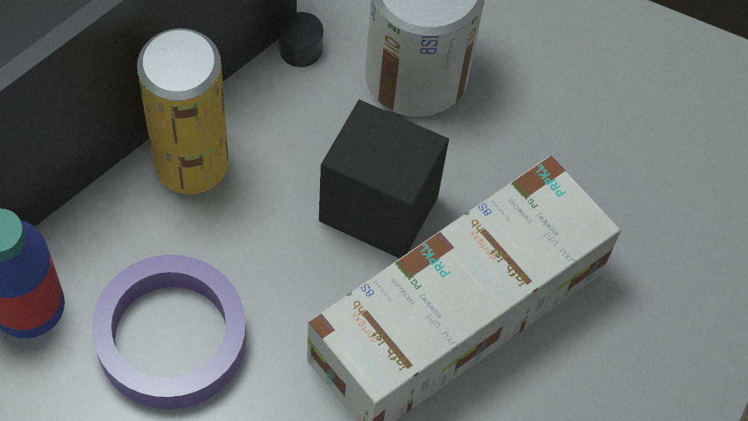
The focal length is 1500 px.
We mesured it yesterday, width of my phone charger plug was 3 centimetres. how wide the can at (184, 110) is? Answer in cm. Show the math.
Distance ≈ 96.4 cm
Opposite edges: (146, 115), (223, 107)
Size in pixels = √((223 − 146)² + (115 − 107)²) = 77 px
Real size = distance × size in pixels ÷ focal length = 96.4 × 77 ÷ 1500 = 4.9 cm
